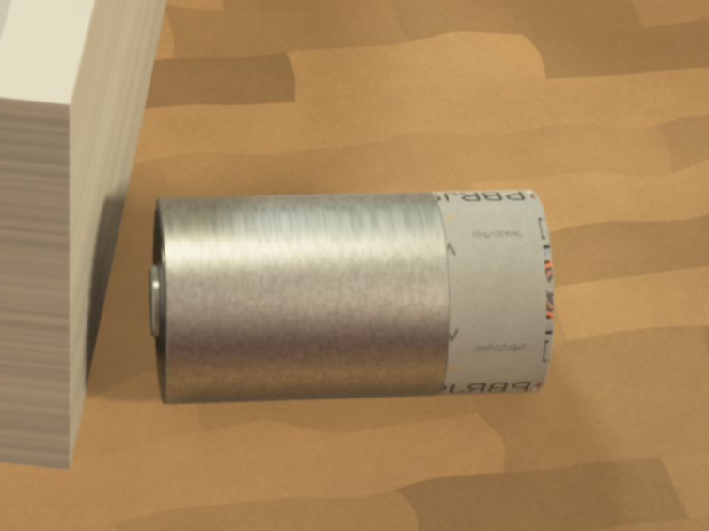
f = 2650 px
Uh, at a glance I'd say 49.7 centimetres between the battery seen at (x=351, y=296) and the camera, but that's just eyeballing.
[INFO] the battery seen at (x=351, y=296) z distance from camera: 41 centimetres
